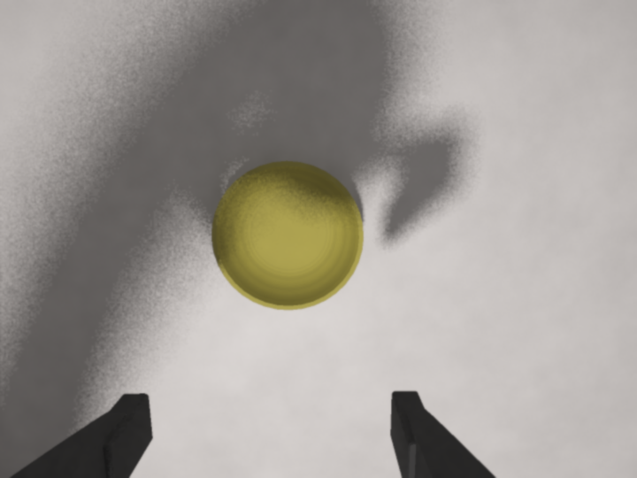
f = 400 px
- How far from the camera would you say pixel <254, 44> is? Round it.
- Looks like 25 centimetres.
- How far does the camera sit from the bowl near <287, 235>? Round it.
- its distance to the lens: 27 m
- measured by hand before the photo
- It looks closer to 27 centimetres, so I'd double-check that 27 m.
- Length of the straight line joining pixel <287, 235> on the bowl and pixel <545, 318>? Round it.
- Roughly 20 centimetres.
